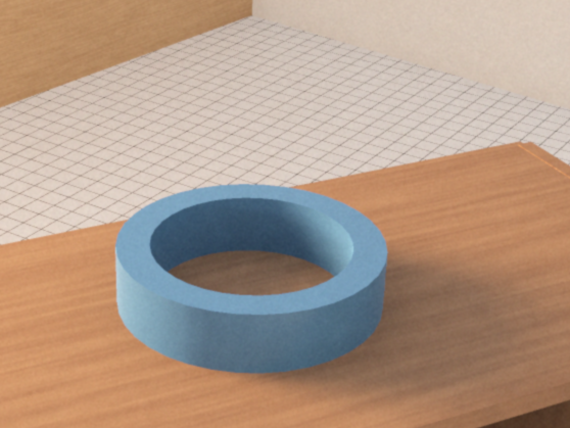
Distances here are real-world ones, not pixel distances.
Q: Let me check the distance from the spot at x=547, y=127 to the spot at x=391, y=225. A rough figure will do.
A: My estimate is 3.26m.
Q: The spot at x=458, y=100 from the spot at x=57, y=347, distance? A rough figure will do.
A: Around 3.49m.
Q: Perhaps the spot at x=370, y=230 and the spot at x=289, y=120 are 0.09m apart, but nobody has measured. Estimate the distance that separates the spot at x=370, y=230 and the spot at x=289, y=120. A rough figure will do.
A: Close to 3.23m.
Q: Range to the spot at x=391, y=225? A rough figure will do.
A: Looks like 0.56m.
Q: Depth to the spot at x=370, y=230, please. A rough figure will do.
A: Maybe 0.5m.
